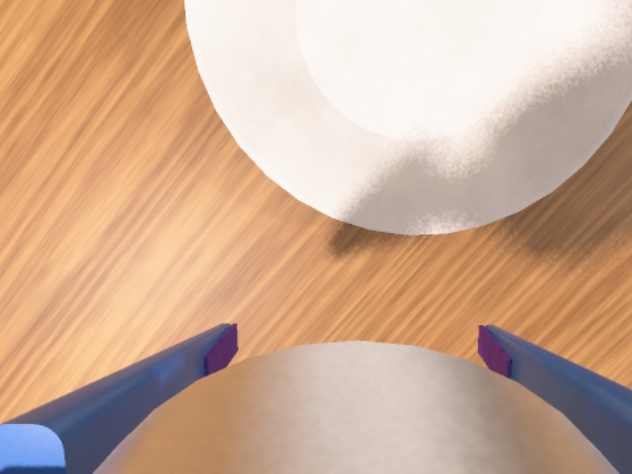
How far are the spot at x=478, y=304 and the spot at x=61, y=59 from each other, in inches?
Approximately 8.2 in.
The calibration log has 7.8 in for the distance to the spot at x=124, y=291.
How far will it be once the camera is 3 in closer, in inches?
4.8 in.
